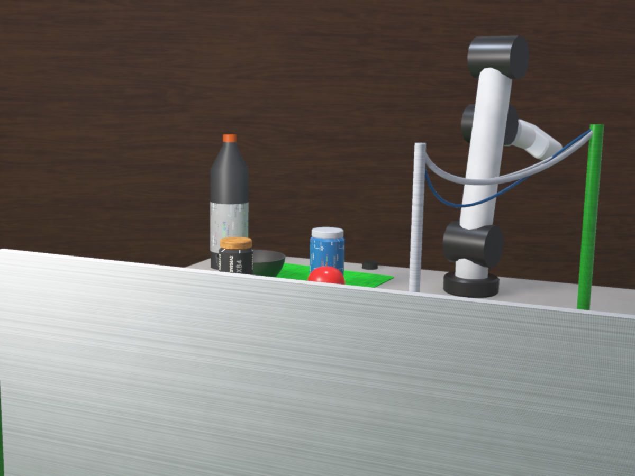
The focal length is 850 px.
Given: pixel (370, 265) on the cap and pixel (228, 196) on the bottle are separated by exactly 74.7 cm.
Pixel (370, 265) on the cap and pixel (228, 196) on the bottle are 74.7 cm apart.
